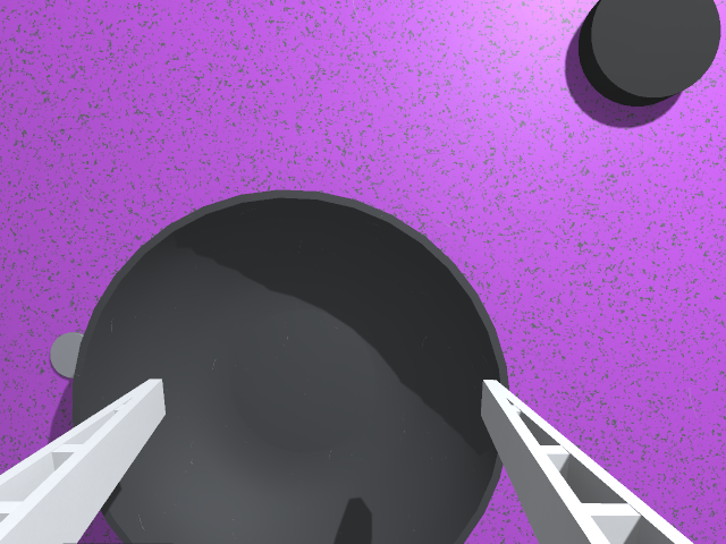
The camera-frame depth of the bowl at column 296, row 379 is 21.7 cm.
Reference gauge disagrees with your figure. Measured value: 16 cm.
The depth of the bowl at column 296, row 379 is 16 cm.
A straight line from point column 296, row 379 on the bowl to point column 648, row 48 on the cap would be 15.4 cm long.
